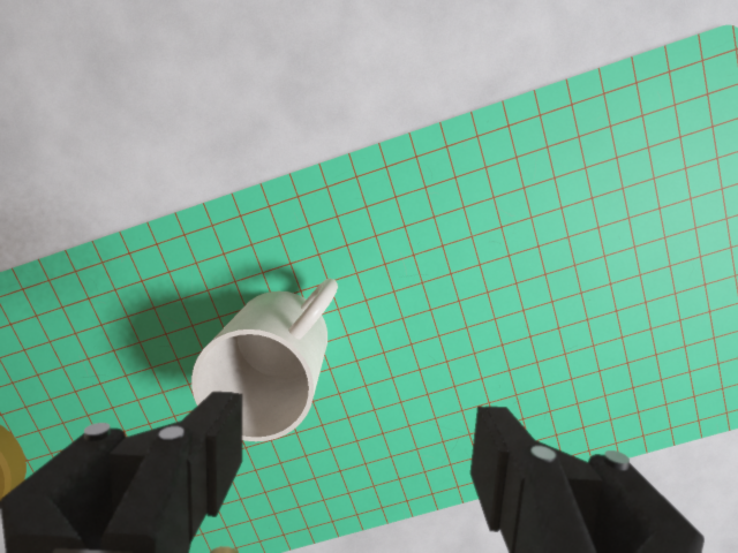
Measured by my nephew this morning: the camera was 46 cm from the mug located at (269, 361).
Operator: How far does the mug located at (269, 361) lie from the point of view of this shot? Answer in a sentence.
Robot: The depth is 46 cm.
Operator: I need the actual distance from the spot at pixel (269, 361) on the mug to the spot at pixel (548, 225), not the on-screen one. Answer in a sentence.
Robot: It comes to 30.4 cm.
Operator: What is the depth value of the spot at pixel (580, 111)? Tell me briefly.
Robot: Depth: 40.8 cm.
